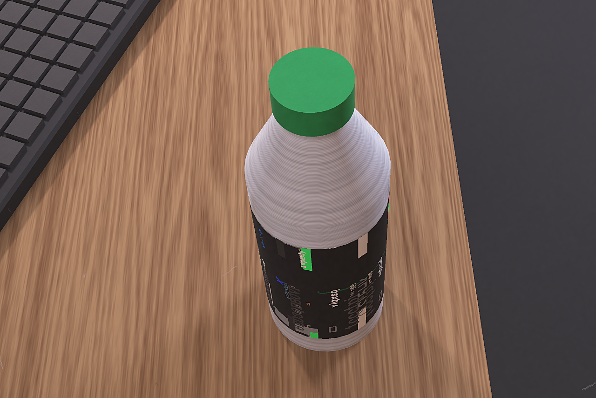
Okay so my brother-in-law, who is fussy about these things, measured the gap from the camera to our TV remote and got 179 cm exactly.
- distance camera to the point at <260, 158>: 32 cm
